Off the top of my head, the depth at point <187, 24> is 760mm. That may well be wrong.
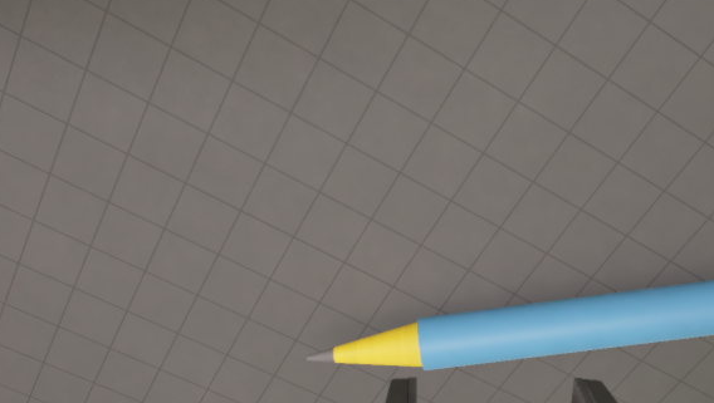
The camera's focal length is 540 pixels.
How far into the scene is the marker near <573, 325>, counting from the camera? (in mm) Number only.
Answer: 135
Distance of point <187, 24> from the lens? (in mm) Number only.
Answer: 128
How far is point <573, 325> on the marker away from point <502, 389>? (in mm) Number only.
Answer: 39
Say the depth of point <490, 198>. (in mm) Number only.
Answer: 137
